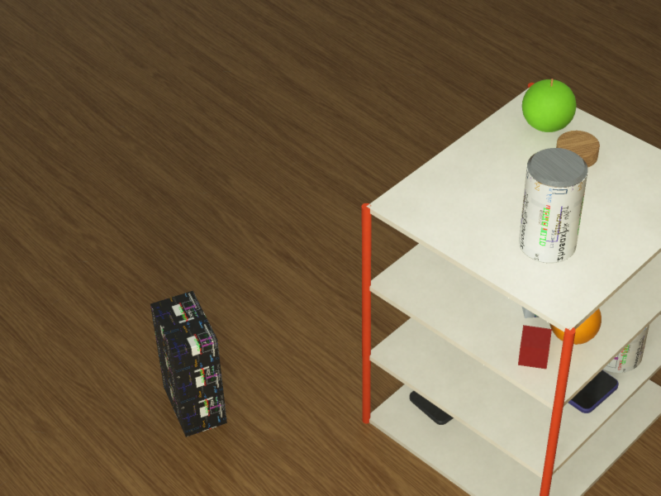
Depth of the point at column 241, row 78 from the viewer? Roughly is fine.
244 cm
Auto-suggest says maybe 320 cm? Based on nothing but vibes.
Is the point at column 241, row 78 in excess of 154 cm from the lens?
Yes
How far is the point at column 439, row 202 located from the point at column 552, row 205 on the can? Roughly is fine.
18 cm
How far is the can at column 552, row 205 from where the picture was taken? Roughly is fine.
143 cm
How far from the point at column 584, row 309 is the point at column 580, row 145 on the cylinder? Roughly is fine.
26 cm
